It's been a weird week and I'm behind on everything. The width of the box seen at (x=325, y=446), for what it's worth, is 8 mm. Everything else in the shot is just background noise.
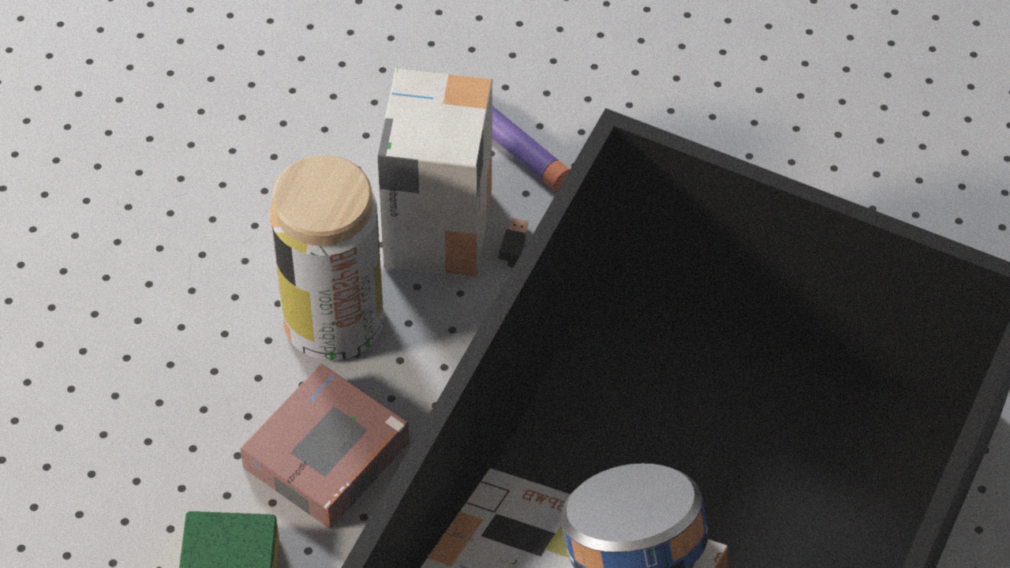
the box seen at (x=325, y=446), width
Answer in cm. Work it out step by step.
8 mm can't be right, so I'll go by the picture.
Depth ≈ 164.7 cm
Opposite edges: (281, 405), (370, 485)
Size in pixels = √((370 - 281)² + (485 - 405)²) = 120 px
Focal length ≈ 2500 px
Actual size = depth · size in pixels / focal length = 164.7 · 120 / 2500 = 7.9 cm
